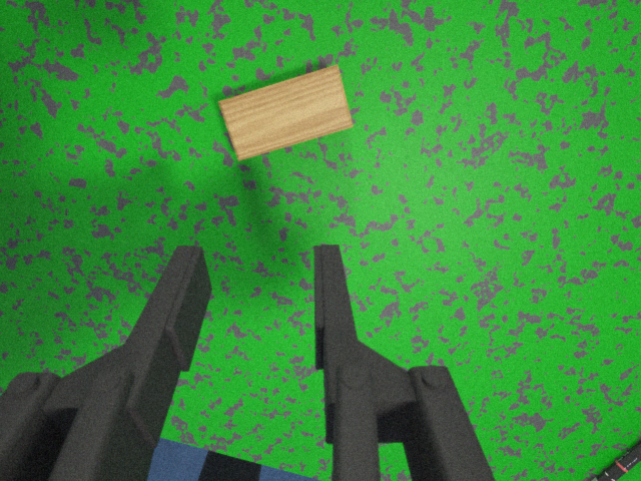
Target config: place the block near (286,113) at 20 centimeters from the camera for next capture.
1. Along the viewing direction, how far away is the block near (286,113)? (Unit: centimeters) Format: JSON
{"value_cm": 17.5}
